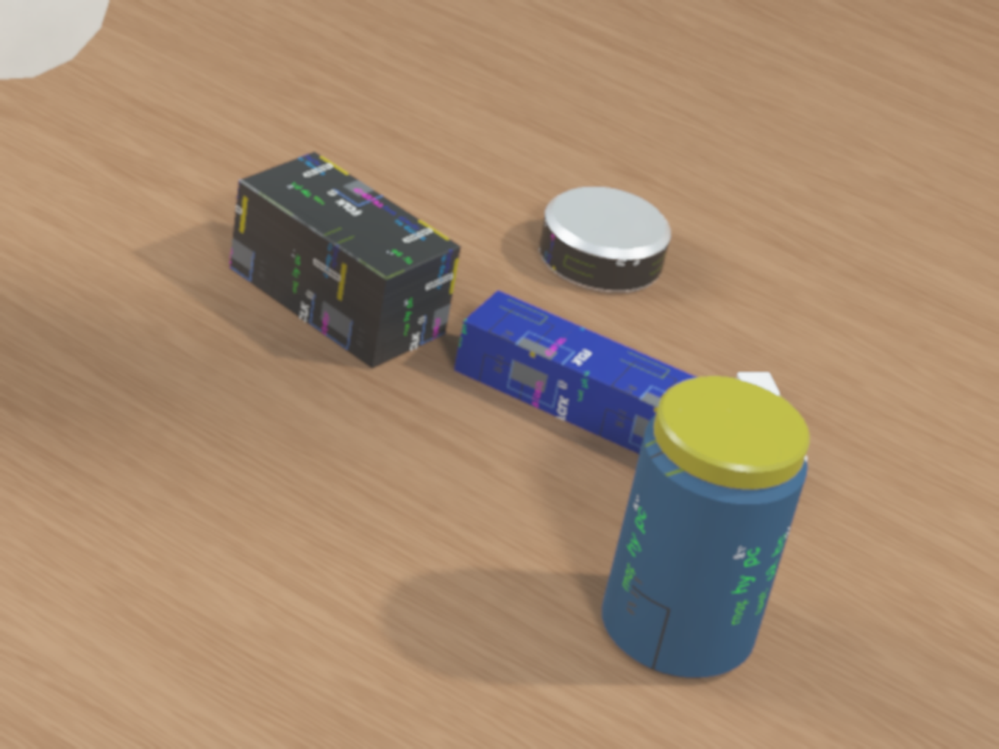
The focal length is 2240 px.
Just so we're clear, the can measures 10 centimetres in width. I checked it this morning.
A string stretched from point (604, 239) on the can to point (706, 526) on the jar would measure 47 centimetres.
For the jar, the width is 10 centimetres.
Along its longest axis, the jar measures 19 centimetres.
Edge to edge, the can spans 10 centimetres.
